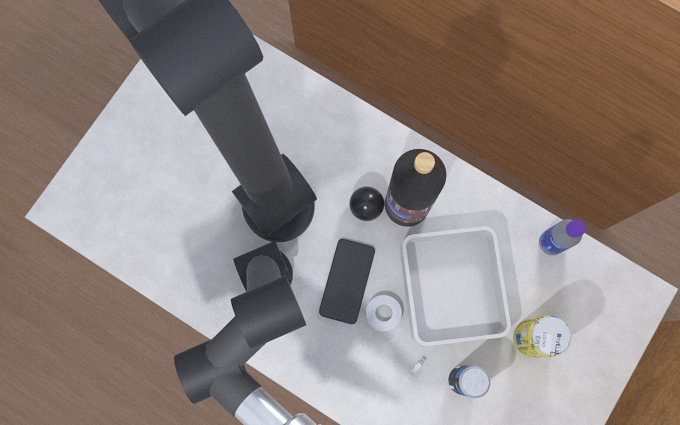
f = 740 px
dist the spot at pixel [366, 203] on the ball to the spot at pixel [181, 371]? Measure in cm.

Around 50.3 cm.

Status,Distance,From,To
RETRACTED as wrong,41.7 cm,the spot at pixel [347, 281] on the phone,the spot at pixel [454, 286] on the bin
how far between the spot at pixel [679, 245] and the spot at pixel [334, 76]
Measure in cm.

Around 121.8 cm, point to point.

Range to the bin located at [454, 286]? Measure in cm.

I'd say 139.7 cm.

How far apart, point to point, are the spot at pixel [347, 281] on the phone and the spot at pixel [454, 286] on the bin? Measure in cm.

It's about 20.4 cm.

